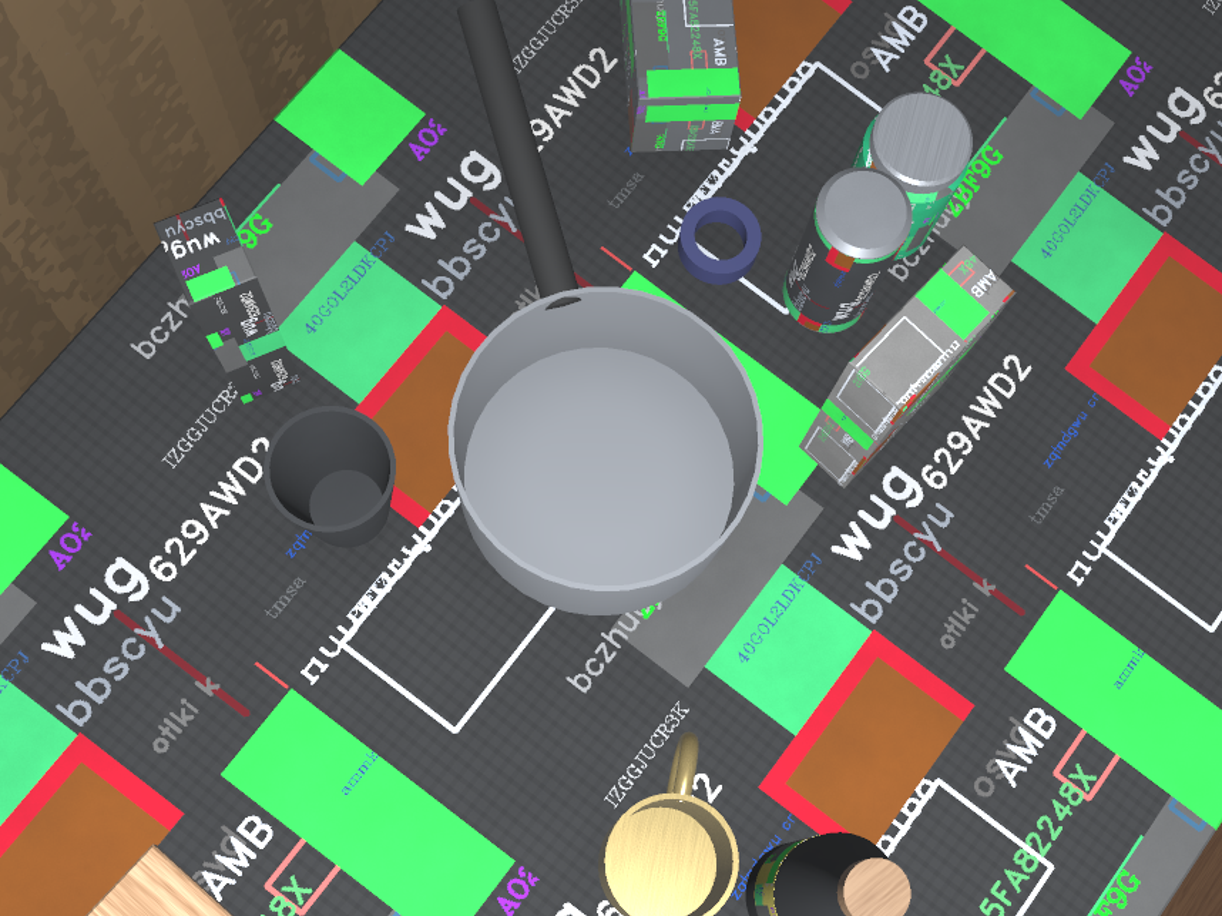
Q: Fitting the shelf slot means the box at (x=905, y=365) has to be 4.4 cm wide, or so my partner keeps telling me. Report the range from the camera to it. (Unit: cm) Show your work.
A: True size ≈ 4.2 cm
Edge pixels: (873, 336), (933, 393)
Apparent size = sqrt((933 - 873)^2 + (393 - 336)^2) = 83 px
Focal length ≈ 1750 px
Depth = focal length * true size / apparent size = 1750 * 4.2 / 83 = 88.6 cm
